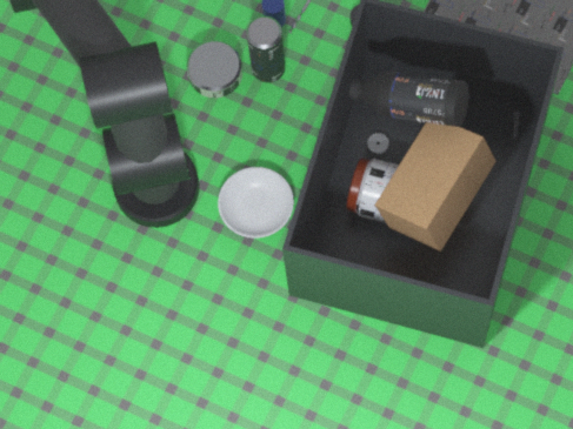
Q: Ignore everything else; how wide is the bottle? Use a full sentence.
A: The span of the bottle from edge to edge is 0.06 metres.
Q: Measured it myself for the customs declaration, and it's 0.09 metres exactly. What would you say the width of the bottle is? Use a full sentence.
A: The true width of the bottle is 0.09 metres.
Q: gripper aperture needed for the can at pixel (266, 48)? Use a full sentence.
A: The physical width of the can at pixel (266, 48) comes out to 0.07 metres.
